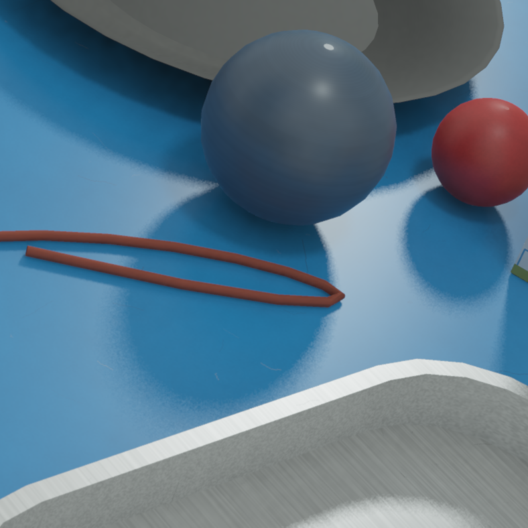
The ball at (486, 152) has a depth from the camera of 69.8 centimeters.
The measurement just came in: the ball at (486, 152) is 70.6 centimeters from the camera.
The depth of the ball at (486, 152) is 70.6 centimeters.
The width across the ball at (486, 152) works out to 4 centimeters.
